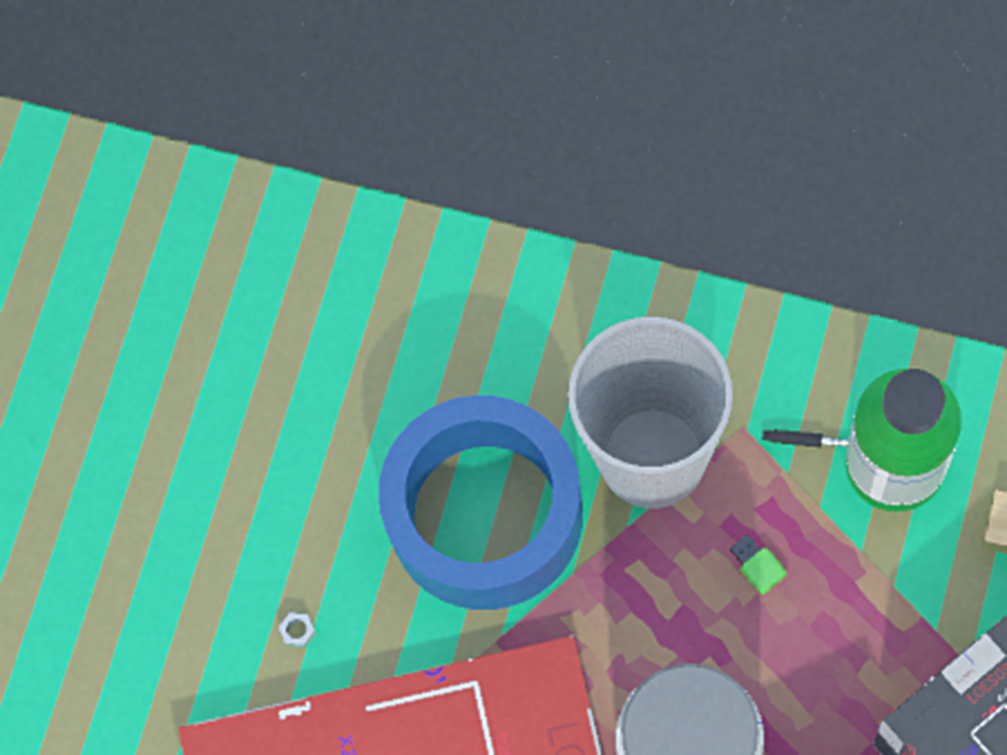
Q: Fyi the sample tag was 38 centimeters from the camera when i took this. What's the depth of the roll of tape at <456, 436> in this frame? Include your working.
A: Actual span ≈ 10.3 cm
Edges: (380, 502), (581, 502)
Span in the image = 581 - 380 = 201 px
Focal length ≈ 2550 px
Distance = focal length · actual span / span in the image = 2550 · 10.3 / 201 = 130.7 cm
